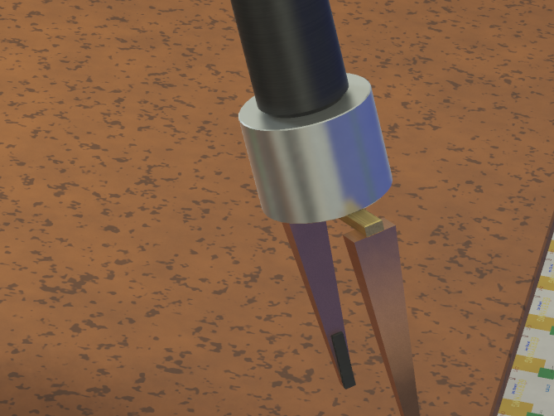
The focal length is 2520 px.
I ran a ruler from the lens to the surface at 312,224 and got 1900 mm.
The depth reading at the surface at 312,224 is 1900 mm.
